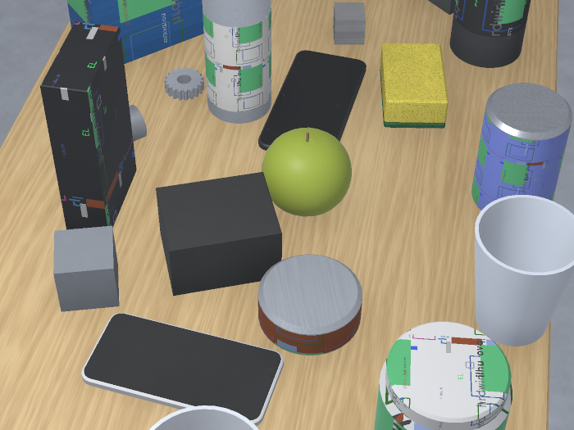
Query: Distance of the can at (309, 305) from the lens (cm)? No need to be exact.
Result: 92 cm.
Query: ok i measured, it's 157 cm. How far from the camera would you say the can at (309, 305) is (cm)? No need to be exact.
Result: 157 cm.
